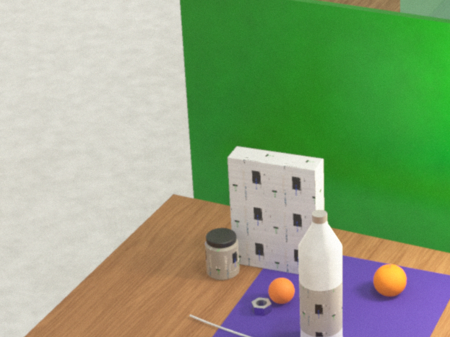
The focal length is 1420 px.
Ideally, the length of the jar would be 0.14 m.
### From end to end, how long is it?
about 0.12 m

